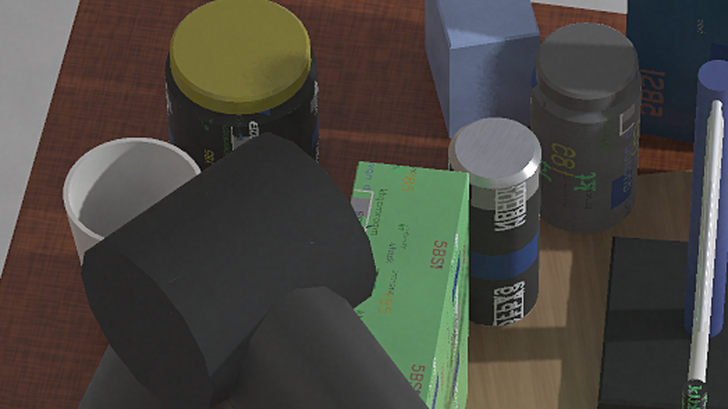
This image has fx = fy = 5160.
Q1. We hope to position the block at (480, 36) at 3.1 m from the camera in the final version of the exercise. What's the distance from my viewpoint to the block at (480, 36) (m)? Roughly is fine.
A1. 3 m

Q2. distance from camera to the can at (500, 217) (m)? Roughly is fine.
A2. 2.9 m

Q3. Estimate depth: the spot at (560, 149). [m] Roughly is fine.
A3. 3 m

